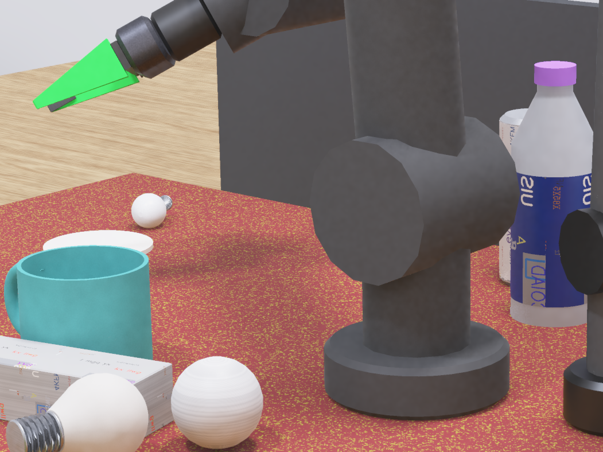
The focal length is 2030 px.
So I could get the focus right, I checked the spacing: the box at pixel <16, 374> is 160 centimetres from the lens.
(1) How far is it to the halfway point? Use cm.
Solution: 80 cm
